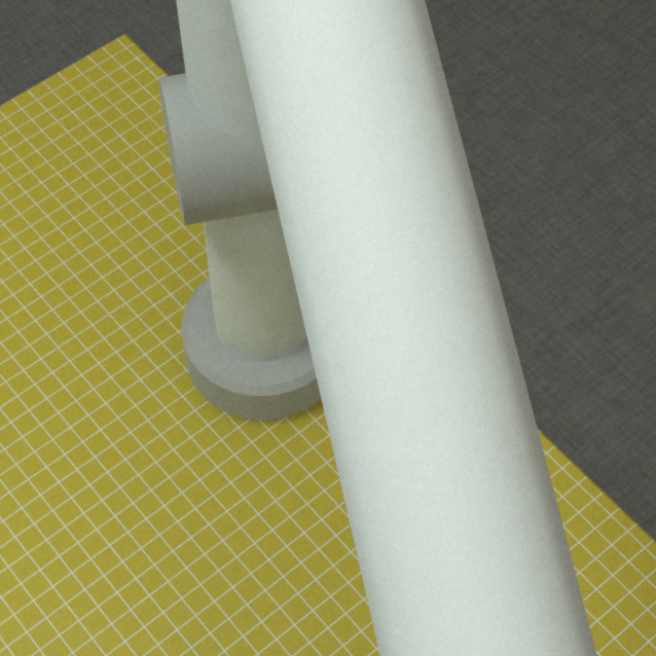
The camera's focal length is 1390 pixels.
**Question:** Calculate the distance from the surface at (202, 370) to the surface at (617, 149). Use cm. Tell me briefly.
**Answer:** Estimated: 125.3 cm.

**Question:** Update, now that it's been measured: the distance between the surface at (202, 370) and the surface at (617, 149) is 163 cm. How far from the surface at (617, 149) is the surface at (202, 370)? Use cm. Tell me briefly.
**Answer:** According to the information above, 163 cm.

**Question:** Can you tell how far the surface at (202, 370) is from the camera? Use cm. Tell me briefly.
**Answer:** The depth is 97.6 cm.

